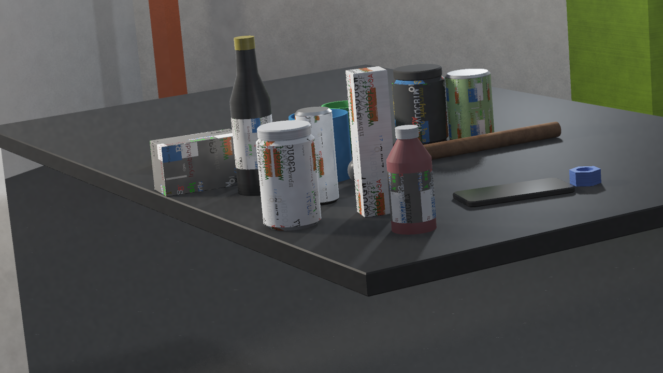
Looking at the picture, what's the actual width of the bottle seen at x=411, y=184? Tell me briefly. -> I'd estimate 0.06 m.
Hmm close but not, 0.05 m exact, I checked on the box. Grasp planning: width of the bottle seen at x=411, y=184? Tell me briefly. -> 0.05 m wide.
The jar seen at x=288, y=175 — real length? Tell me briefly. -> It's 0.13 m long.
